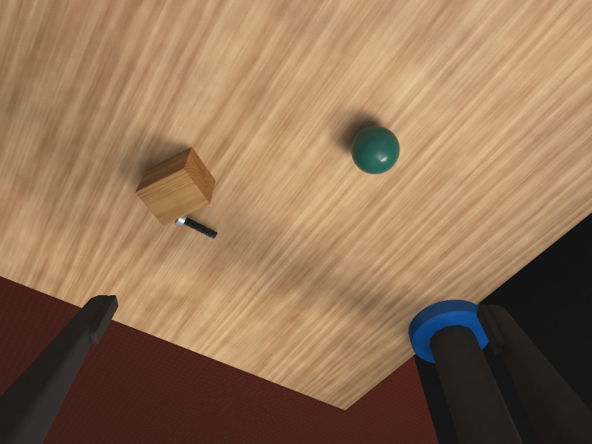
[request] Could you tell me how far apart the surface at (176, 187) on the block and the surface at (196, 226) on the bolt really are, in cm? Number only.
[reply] 6.7
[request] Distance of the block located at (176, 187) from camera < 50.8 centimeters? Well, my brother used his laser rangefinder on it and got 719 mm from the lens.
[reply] no
